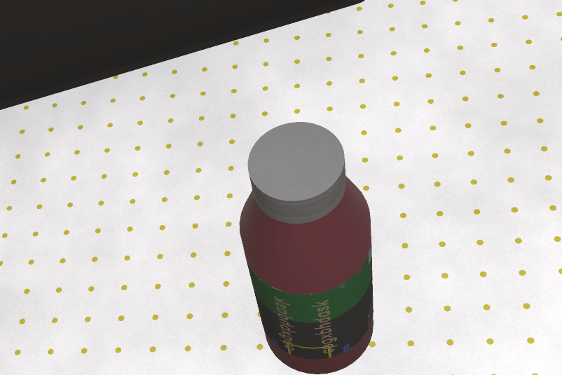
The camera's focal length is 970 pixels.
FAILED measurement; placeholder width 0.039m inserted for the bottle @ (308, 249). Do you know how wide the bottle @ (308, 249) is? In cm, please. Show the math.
Distance from the camera ≈ 32.7 cm
Opposite edges: (244, 250), (370, 245)
Apparent size = √((370 − 244)² + (250 − 245)²) = 126 px
Real size = distance from the camera × apparent size ÷ focal length = 32.7 × 126 ÷ 970 = 4.2 cm
